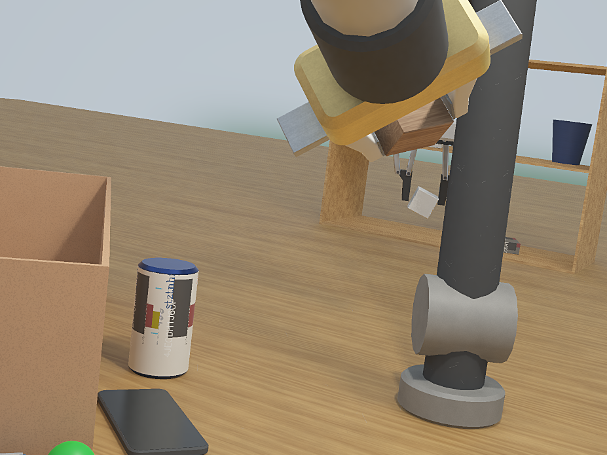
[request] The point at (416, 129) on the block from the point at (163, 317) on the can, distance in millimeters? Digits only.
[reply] 519
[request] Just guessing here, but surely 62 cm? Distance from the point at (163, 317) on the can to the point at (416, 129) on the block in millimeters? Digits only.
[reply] 519
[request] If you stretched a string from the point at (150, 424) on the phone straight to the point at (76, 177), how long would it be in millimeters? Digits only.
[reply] 547
